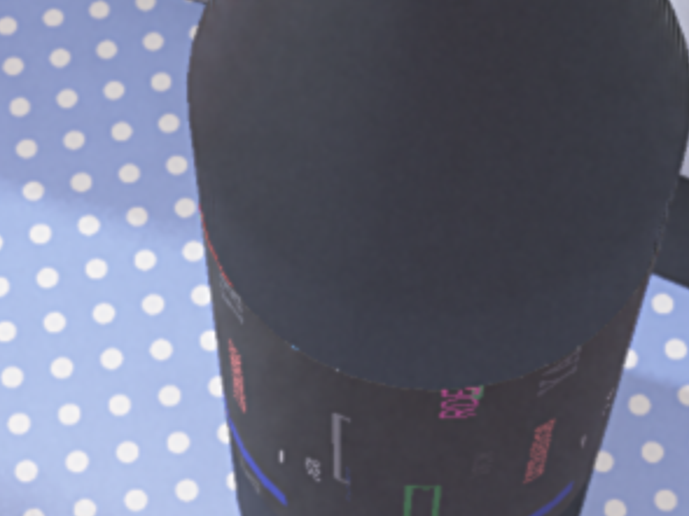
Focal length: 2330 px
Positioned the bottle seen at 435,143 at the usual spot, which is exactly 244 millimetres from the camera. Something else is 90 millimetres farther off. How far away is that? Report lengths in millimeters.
334 millimetres
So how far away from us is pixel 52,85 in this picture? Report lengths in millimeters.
432 millimetres
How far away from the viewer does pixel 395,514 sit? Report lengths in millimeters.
328 millimetres
